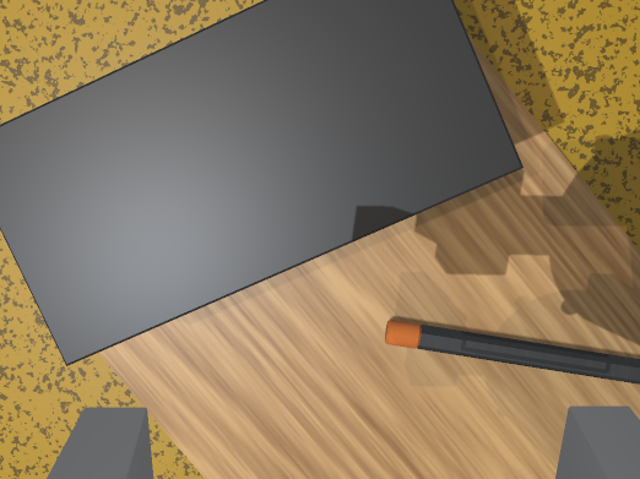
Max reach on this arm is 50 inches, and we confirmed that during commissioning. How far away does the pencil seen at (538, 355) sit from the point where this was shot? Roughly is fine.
~12 inches
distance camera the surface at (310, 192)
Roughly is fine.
~9 inches
